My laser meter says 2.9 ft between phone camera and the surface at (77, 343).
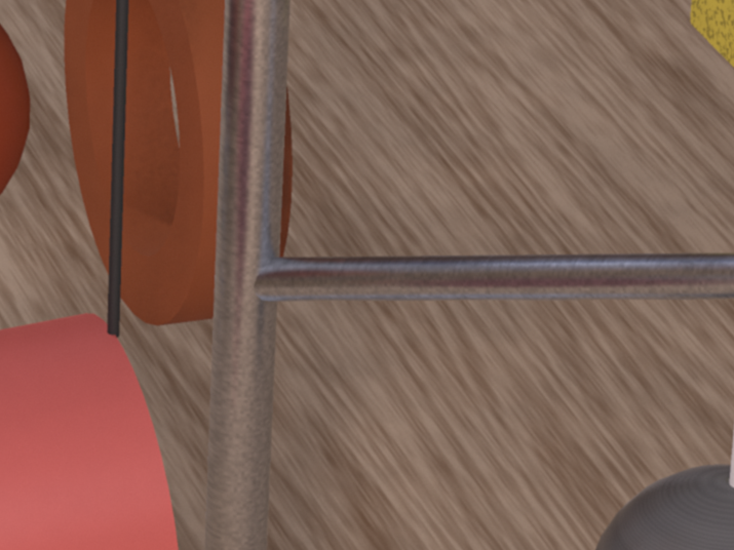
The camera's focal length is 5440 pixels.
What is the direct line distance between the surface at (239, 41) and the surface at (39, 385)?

roughly 0.3 ft

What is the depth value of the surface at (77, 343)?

2.9 ft

